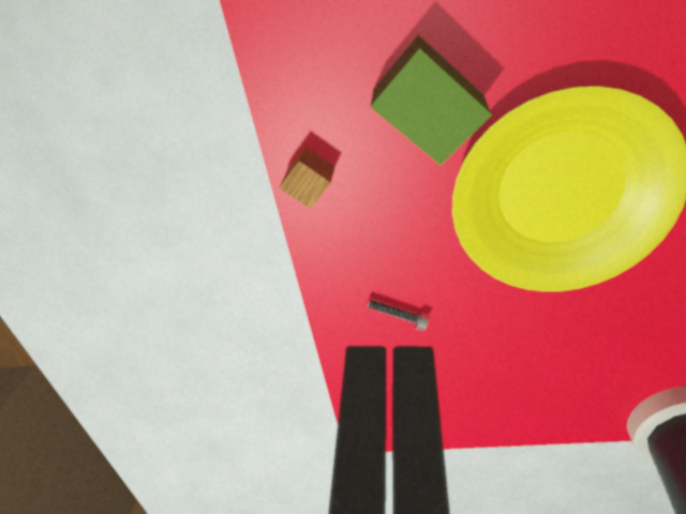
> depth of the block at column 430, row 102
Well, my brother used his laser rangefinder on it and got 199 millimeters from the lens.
The camera depth at the block at column 430, row 102 is 199 millimeters.
